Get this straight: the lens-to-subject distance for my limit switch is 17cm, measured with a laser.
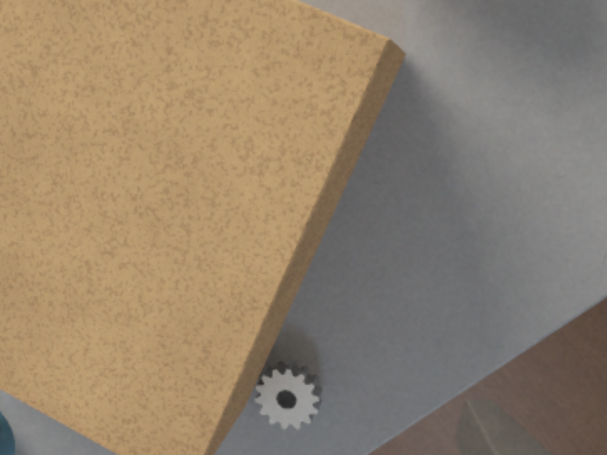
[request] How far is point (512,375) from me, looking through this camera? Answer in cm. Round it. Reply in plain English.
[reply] 116cm or so.
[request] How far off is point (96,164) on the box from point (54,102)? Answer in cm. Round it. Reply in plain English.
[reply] Just about 3cm.
